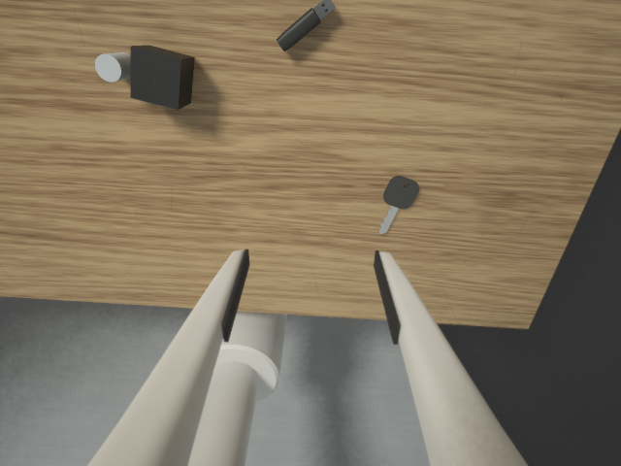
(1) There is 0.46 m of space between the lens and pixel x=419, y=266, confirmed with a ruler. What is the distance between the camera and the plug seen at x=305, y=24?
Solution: 0.321 m
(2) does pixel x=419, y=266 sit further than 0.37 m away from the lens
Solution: Yes
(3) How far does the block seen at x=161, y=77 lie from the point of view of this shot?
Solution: 0.325 m
